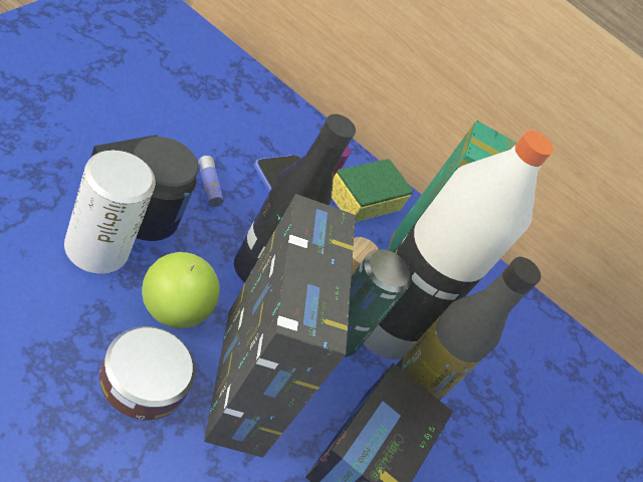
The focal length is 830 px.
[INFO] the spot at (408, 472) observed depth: 76.9 centimeters
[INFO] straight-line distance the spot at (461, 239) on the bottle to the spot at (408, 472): 22.3 centimeters
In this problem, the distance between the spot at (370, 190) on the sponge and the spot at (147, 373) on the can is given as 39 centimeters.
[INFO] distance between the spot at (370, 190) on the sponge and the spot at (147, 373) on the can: 39 centimeters
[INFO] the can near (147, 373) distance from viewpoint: 74.7 centimeters
